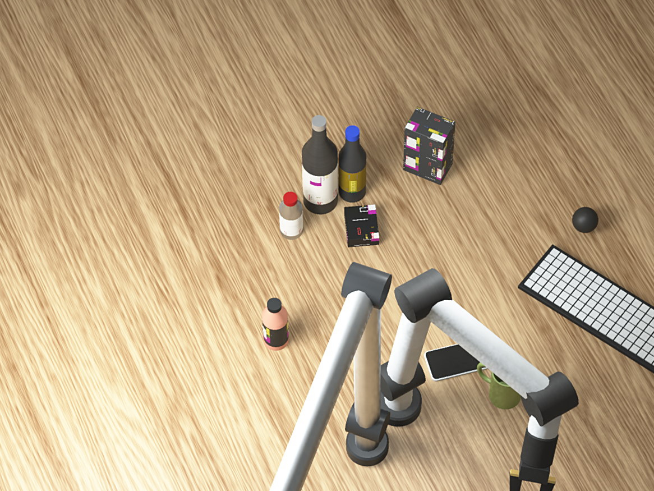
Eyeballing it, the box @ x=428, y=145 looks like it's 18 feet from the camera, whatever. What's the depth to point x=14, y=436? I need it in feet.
Roughly 15 feet.
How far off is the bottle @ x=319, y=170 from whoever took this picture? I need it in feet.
Roughly 16 feet.
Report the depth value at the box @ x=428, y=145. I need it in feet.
Roughly 16 feet.
